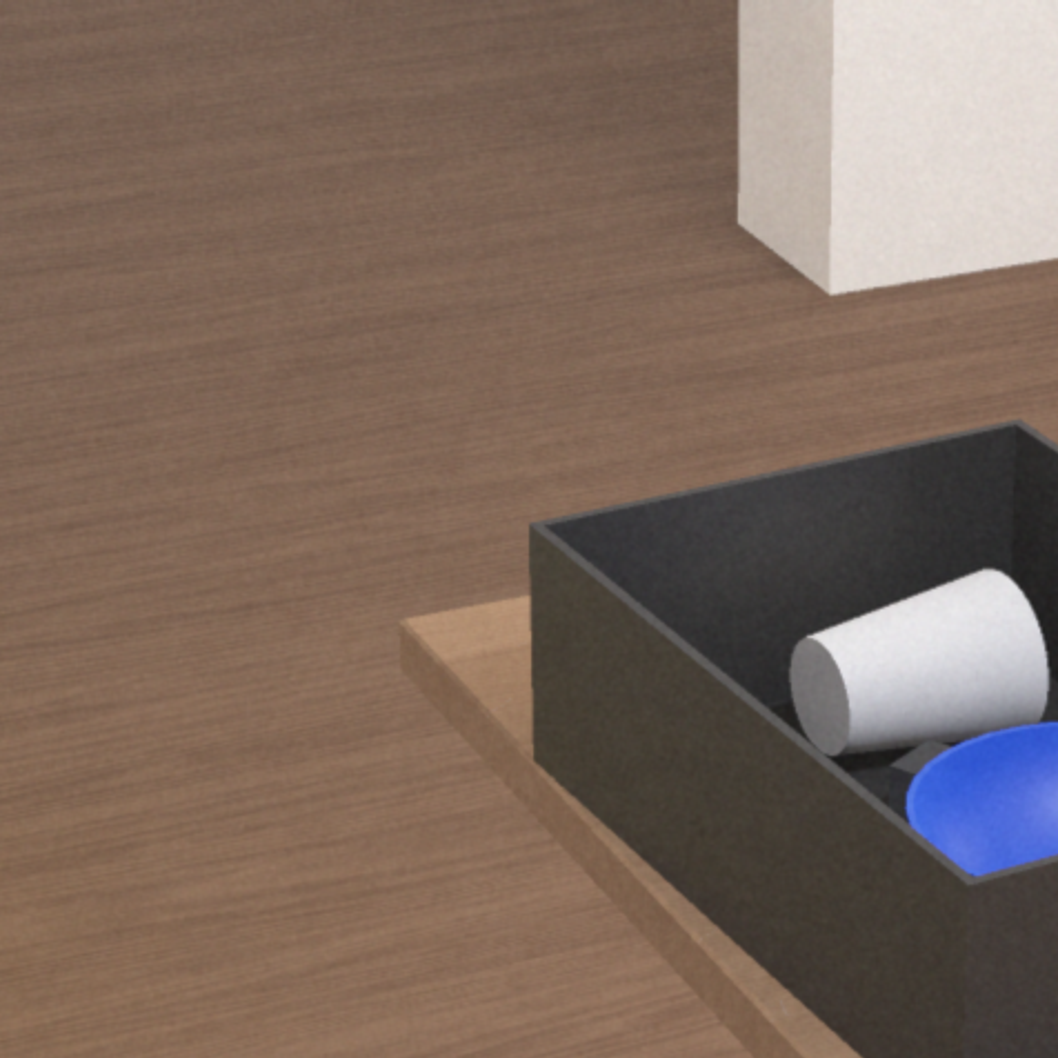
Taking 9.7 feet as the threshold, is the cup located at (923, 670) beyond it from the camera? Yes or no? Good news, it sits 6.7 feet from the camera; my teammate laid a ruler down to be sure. no
